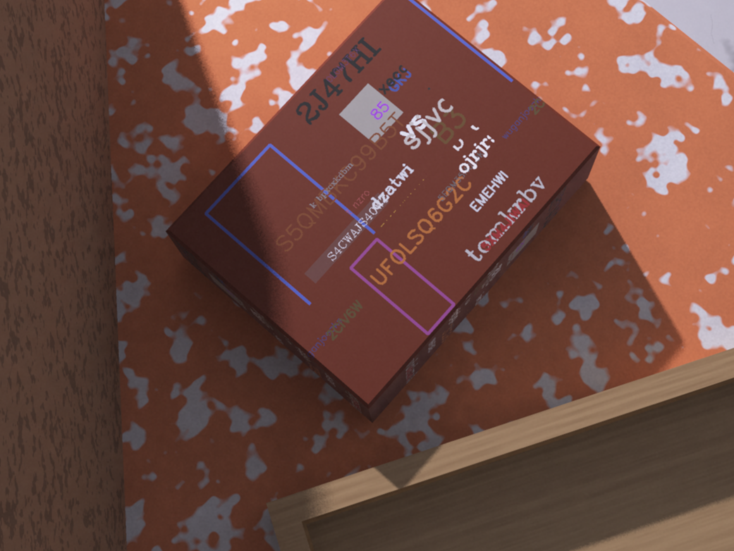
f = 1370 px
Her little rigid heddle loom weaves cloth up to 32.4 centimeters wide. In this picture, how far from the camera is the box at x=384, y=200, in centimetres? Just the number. 34.2
